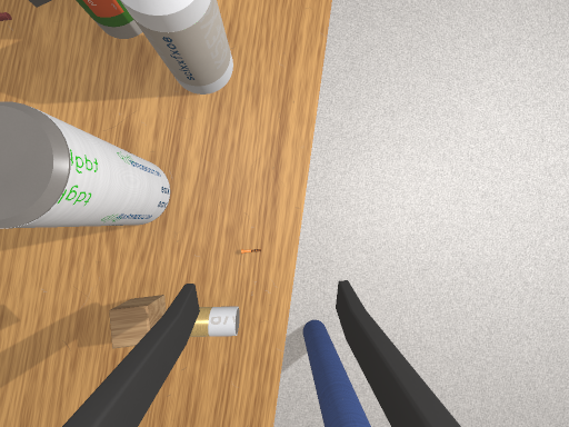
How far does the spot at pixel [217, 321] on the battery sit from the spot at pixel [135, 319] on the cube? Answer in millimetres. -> 70
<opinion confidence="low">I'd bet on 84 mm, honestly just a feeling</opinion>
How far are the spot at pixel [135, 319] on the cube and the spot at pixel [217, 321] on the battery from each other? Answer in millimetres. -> 70
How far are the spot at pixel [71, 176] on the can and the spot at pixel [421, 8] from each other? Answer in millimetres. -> 1330
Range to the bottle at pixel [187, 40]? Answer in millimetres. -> 172
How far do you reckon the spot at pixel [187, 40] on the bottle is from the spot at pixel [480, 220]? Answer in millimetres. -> 1137
